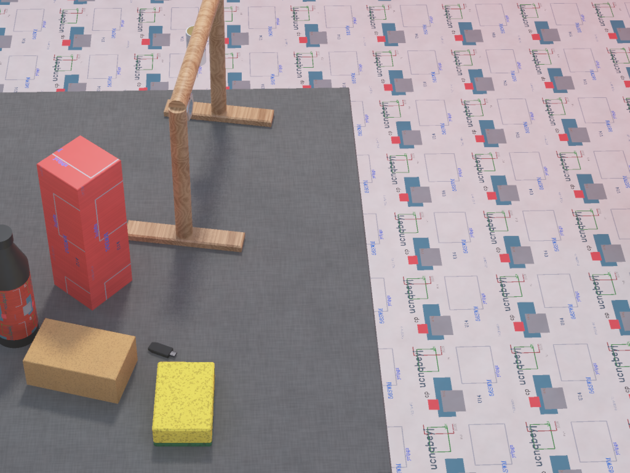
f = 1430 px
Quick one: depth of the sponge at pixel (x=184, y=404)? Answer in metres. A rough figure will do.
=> 1.7m
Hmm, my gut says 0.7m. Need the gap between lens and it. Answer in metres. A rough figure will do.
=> 1.7m
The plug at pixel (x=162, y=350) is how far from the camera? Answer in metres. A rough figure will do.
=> 1.8m
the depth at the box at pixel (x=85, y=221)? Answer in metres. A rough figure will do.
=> 1.7m
